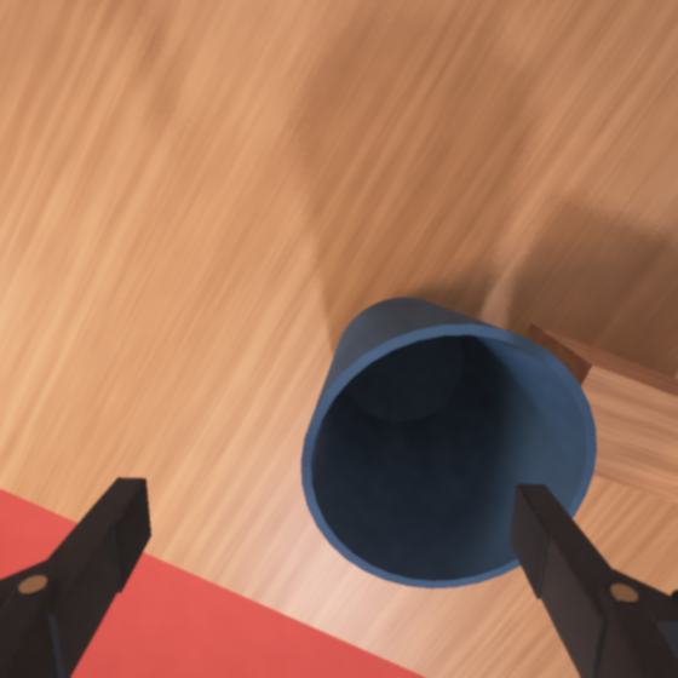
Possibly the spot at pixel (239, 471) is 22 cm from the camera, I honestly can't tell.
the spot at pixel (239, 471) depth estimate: 25 cm
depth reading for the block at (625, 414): 19 cm
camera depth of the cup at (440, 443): 22 cm
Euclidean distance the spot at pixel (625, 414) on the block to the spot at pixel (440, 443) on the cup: 7 cm
